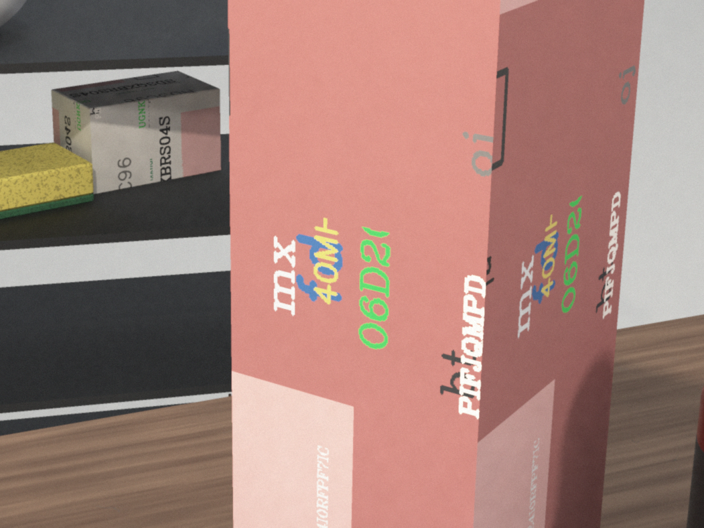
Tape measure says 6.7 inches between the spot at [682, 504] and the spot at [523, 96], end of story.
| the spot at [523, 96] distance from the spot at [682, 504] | 6.7 inches |
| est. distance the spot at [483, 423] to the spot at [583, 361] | 1.7 inches |
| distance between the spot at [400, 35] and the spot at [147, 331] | 33.9 inches |
